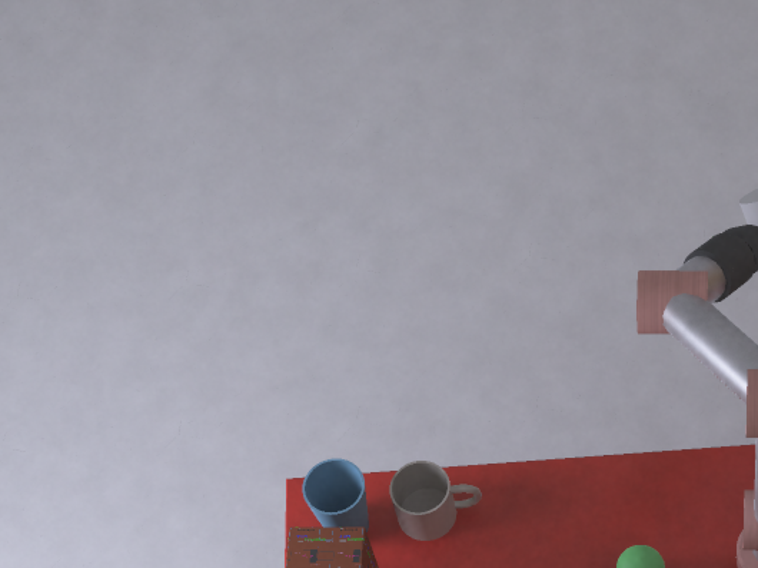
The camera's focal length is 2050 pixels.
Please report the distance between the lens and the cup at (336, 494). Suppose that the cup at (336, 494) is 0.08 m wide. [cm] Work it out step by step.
Physical size ≈ 8.0 cm, as given
Edges: (306, 500), (364, 494)
Apparent size = sqrt((364 - 306)^2 + (500 - 494)^2) = 58 px
Distance from the camera = focal length * physical size / apparent size = 2050 * 8.0 / 58 = 282.8 cm
